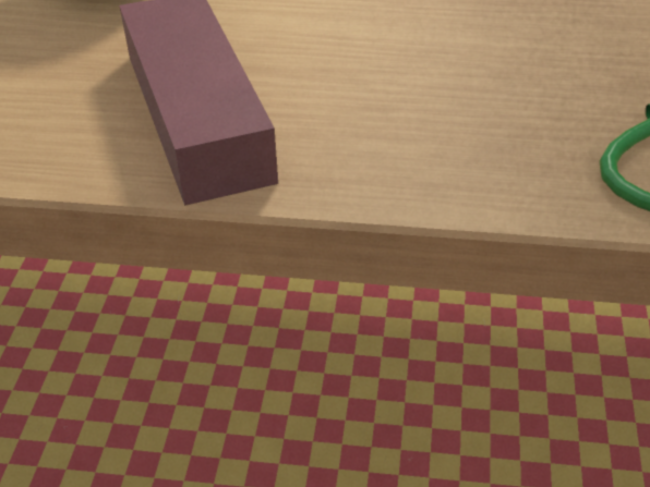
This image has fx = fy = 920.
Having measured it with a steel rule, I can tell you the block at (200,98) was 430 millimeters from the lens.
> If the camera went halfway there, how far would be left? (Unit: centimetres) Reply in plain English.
That comes to 21.5 cm.
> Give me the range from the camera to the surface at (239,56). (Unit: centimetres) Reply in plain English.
It's 51.7 cm away.
